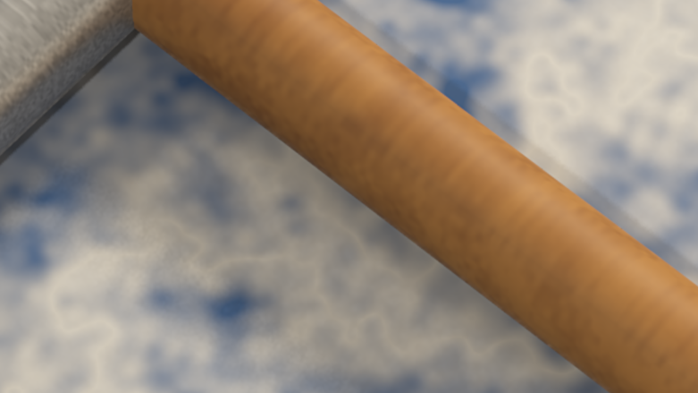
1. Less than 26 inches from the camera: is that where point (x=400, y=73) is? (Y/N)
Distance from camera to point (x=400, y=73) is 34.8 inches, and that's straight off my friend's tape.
N
